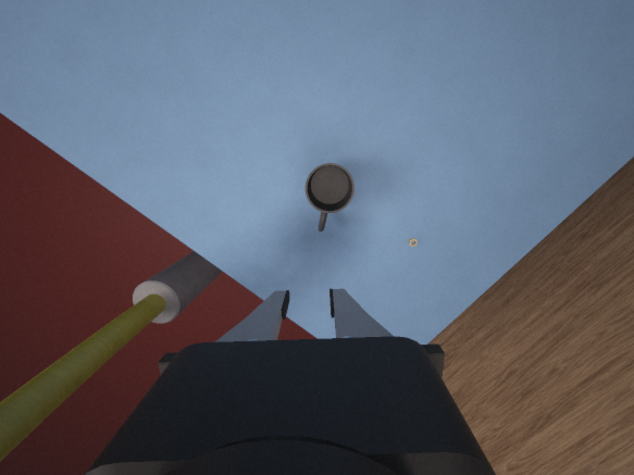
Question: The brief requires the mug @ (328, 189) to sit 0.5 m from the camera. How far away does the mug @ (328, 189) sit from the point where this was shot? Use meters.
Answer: Approx. 0.43 m.

